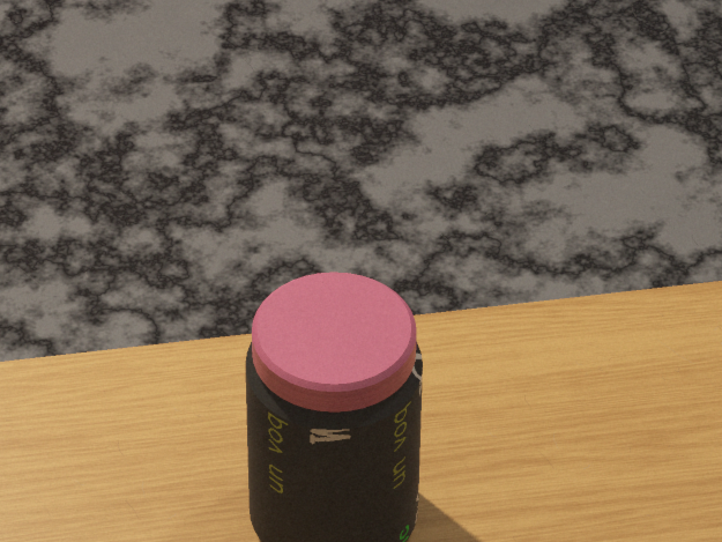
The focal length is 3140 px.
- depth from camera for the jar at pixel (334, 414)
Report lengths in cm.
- 116.4cm
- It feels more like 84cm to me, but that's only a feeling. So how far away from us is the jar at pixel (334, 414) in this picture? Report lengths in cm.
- 116.4cm
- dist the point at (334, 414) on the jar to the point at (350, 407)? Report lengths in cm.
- 0.8cm
